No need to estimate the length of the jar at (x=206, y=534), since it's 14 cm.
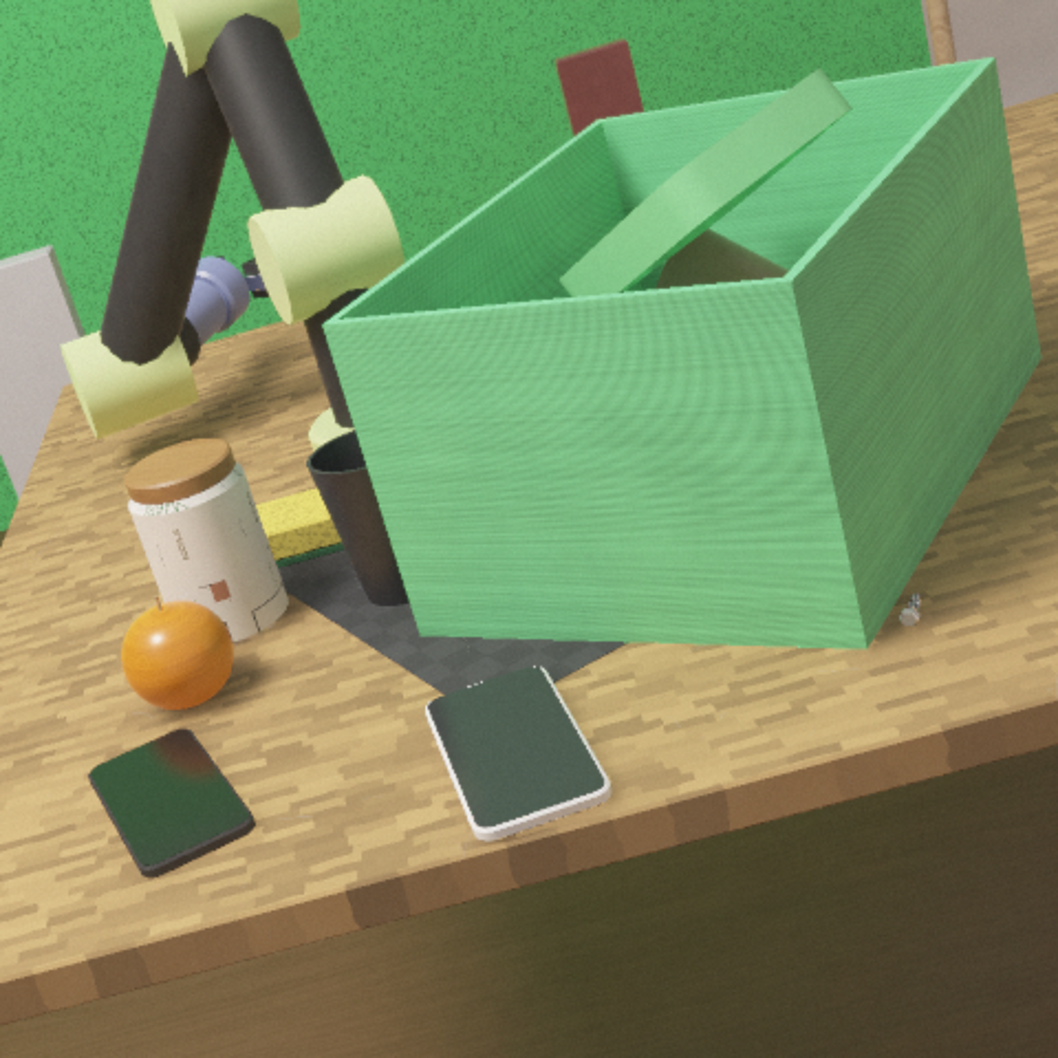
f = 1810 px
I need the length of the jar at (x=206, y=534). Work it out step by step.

Real size = 14.0 cm, as given
No estimate is needed, so the answer is 14.0 cm.
